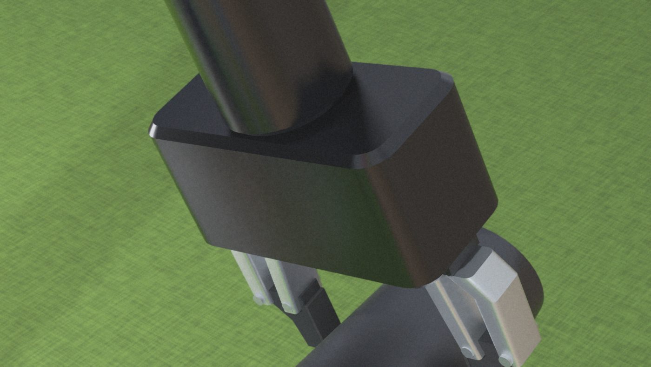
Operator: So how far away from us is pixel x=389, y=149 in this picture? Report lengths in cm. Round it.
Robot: 42 cm
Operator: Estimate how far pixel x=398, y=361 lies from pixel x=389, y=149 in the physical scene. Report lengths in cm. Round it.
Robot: 10 cm
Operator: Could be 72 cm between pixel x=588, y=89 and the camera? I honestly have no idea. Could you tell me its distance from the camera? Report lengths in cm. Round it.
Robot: 140 cm
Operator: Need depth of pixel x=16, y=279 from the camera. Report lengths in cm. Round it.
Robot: 118 cm
